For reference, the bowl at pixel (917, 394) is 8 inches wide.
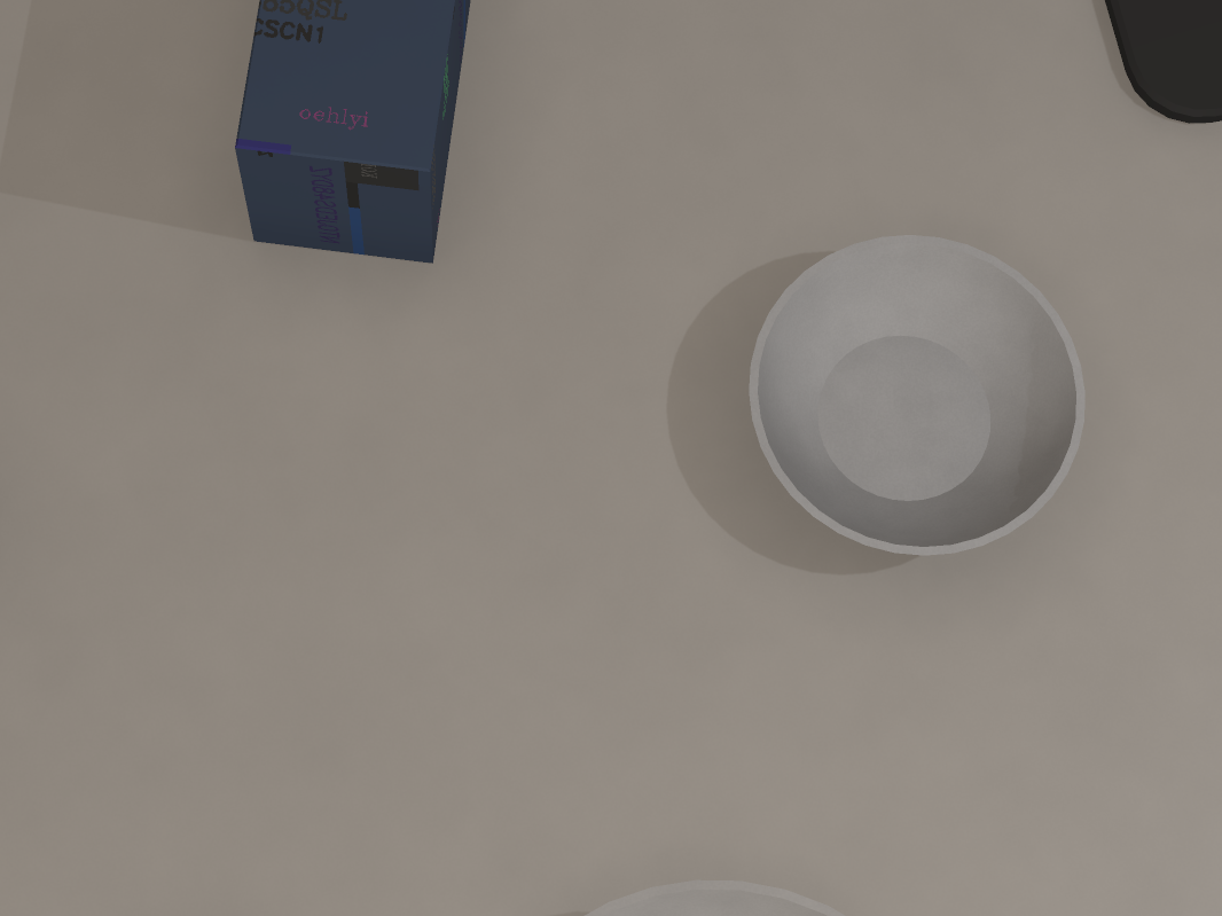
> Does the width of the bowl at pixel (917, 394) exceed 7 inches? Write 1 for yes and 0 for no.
1
